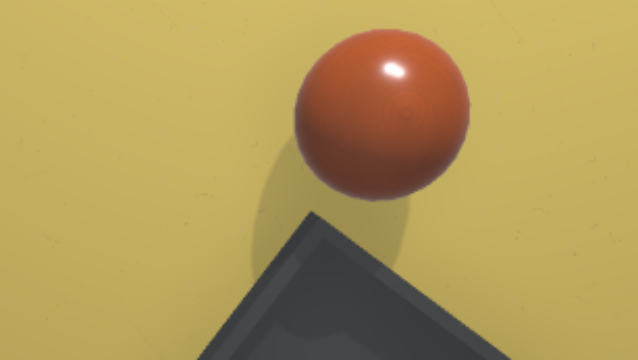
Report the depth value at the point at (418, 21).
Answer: 29 centimeters.
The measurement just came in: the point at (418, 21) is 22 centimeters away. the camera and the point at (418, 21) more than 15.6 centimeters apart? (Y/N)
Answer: Y.
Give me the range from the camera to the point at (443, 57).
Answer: 17.6 centimeters.
